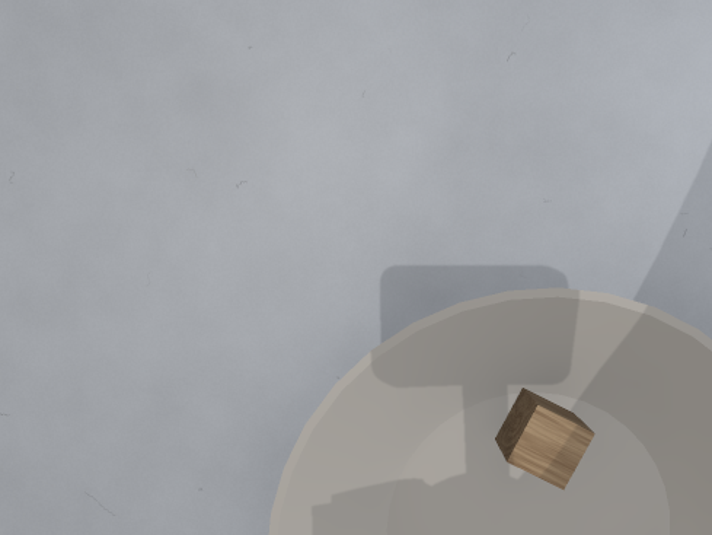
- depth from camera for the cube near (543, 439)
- 0.194 m
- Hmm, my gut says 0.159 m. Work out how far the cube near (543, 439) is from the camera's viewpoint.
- 0.194 m
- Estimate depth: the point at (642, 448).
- 0.215 m
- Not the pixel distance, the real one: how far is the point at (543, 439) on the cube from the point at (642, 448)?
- 0.05 m
